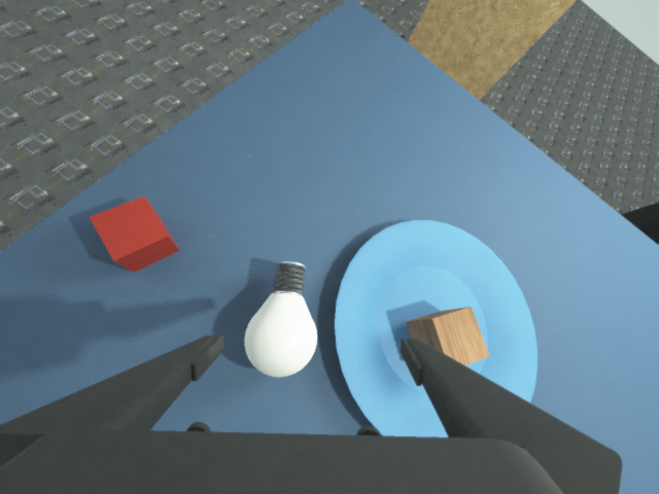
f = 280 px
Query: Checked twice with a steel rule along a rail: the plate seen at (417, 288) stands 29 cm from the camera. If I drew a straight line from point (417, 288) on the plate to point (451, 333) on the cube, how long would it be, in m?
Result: I get 0.063 metres.
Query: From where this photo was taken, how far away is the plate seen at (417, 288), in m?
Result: It's 0.29 metres.
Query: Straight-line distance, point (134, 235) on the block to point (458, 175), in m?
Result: It comes to 0.357 metres.
